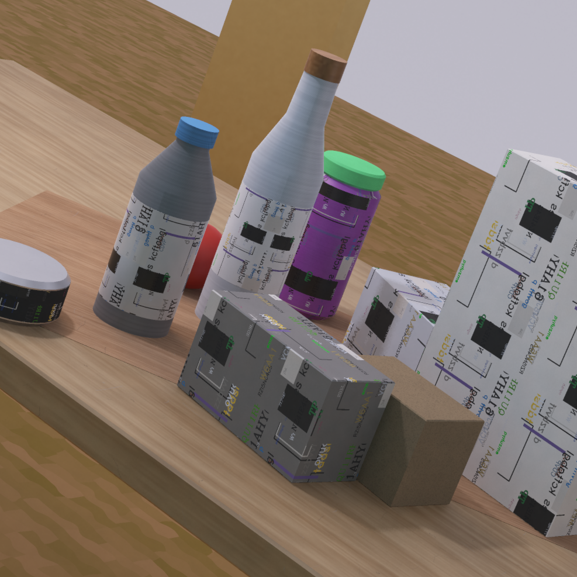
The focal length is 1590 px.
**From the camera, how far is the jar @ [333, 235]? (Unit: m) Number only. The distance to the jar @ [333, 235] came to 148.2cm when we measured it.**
1.482

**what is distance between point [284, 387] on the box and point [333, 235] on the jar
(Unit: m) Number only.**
0.365

